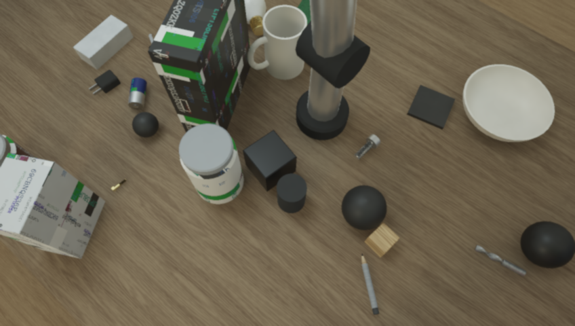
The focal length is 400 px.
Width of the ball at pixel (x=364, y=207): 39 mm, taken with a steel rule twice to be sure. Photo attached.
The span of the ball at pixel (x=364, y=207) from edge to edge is 39 mm.
